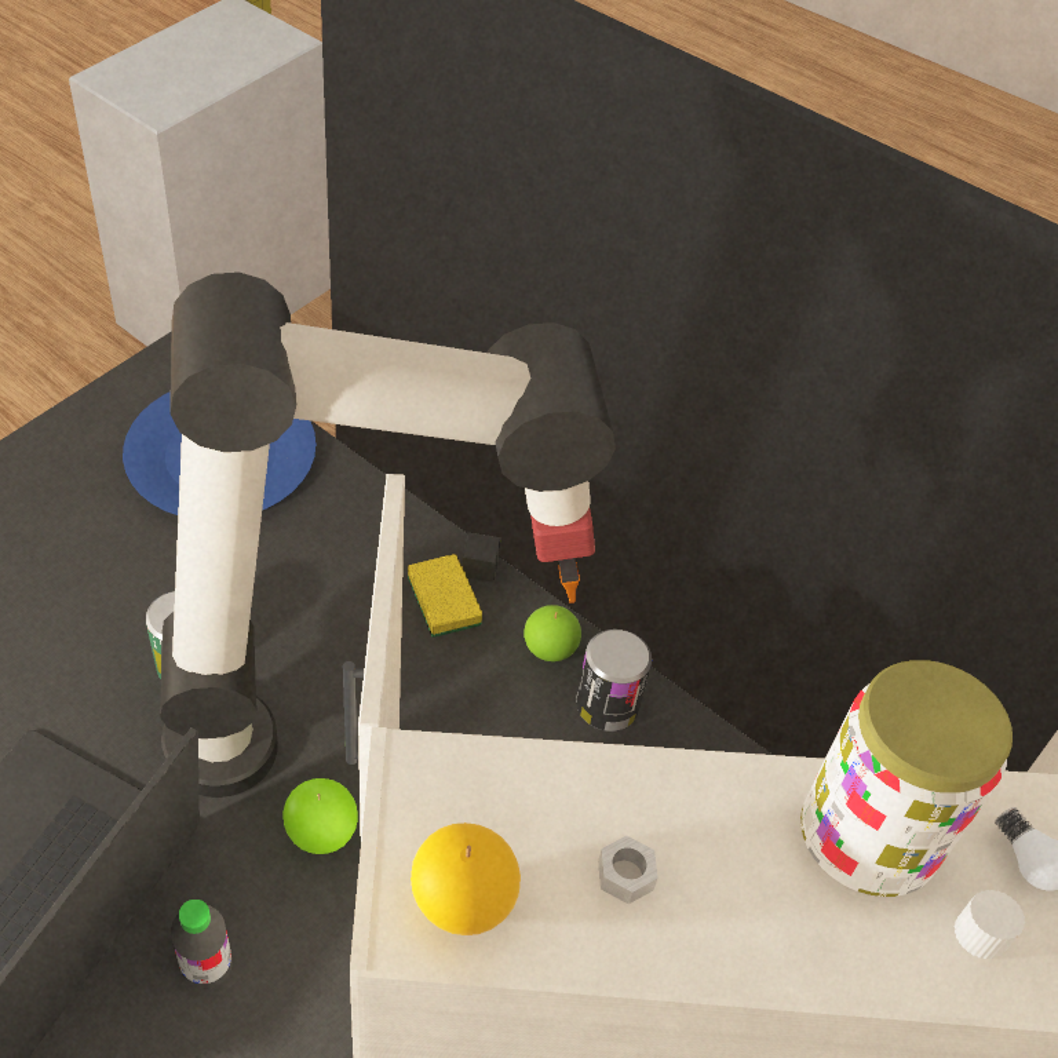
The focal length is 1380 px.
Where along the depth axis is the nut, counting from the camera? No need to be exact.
33 inches
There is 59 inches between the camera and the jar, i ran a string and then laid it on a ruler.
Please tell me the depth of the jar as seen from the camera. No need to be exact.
59 inches
